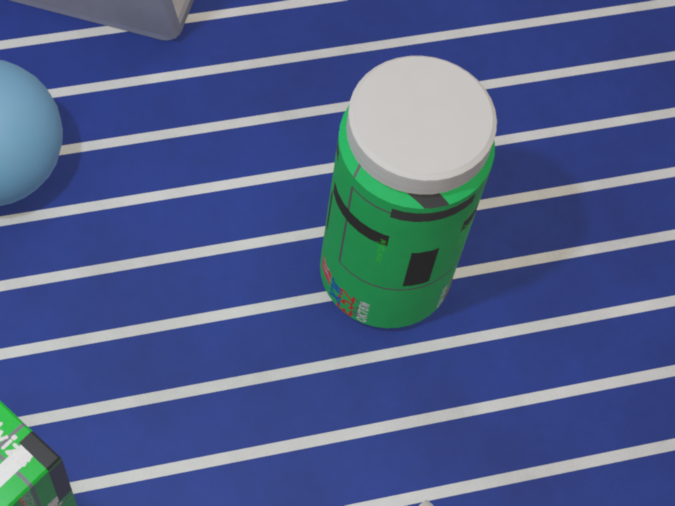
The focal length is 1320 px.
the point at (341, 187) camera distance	56 cm.
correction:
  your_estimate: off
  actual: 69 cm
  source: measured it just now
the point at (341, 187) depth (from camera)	69 cm.
